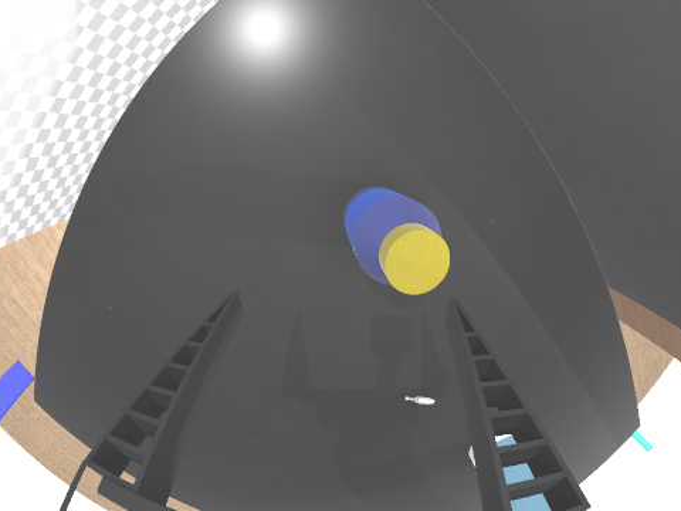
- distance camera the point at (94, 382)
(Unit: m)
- Approx. 0.251 meters
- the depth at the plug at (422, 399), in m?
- Approx. 0.277 meters
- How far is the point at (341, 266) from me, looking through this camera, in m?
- Approx. 0.23 meters
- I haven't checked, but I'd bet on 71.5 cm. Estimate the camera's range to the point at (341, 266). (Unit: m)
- Approx. 0.23 meters
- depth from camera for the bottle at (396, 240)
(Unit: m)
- Approx. 0.123 meters
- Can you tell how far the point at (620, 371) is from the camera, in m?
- Approx. 0.337 meters
